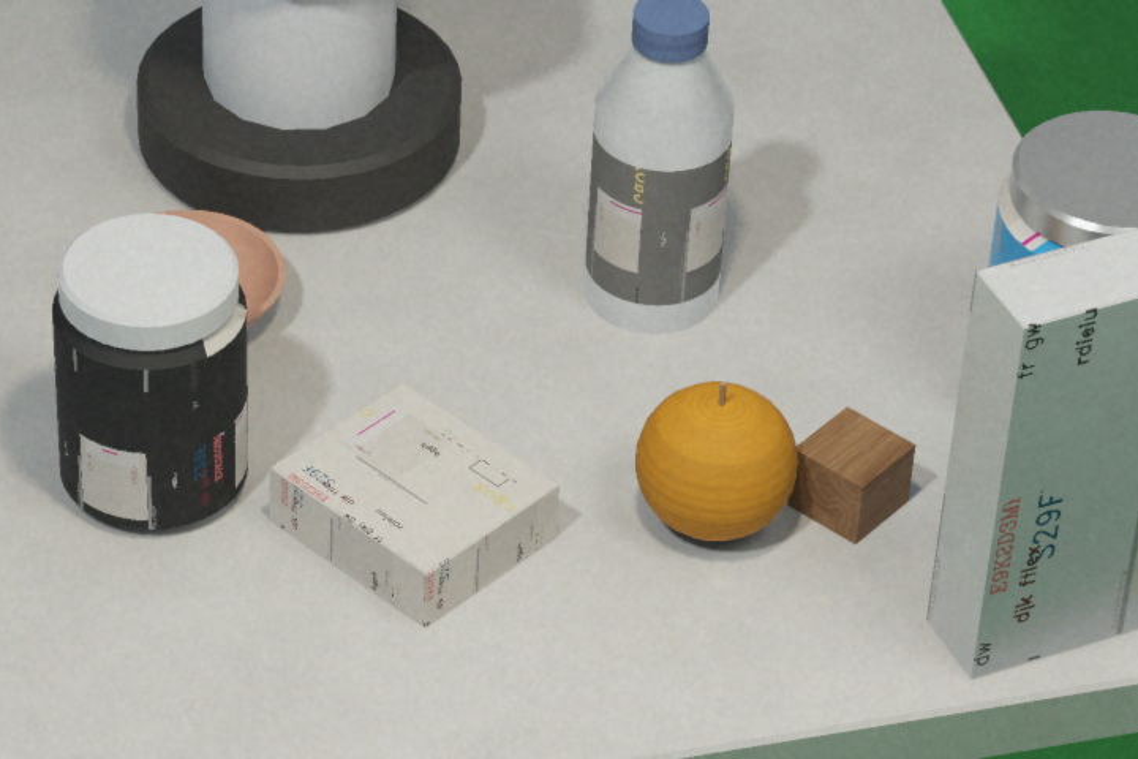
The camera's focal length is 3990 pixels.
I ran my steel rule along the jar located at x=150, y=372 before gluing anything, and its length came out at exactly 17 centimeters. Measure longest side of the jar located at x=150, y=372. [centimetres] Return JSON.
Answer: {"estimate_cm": 17}
